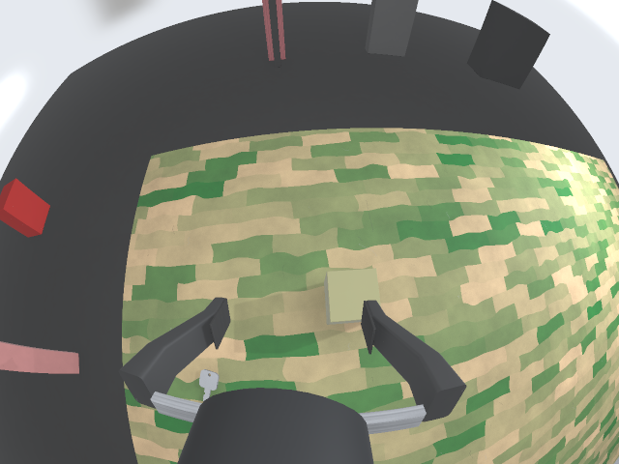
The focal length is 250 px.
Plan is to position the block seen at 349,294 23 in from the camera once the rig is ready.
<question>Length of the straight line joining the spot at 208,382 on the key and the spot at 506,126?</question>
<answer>about 98 in</answer>
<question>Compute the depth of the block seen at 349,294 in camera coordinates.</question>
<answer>about 9.5 in</answer>
